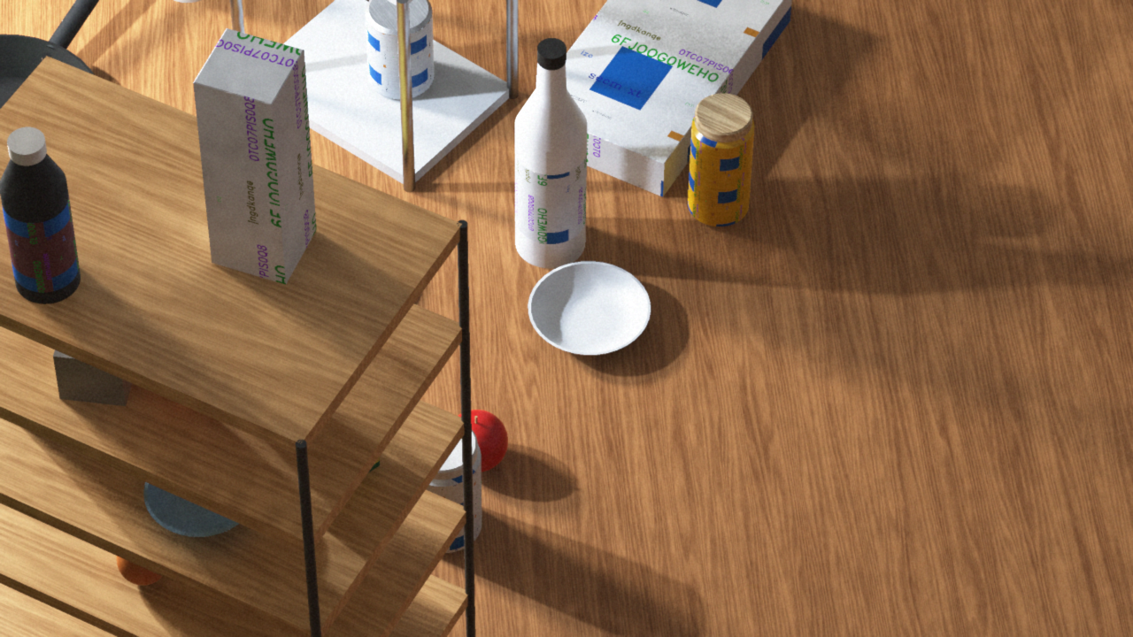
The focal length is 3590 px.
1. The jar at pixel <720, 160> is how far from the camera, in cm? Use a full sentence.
The camera depth at the jar at pixel <720, 160> is 383 cm.
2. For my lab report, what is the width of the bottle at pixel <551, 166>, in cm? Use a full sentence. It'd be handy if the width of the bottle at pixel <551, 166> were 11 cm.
The true width of the bottle at pixel <551, 166> is 7 cm.
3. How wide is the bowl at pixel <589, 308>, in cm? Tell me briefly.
For the bowl at pixel <589, 308>, the width is 13 cm.
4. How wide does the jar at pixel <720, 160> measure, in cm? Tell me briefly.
Width-wise, the jar at pixel <720, 160> comes in at 7 cm.
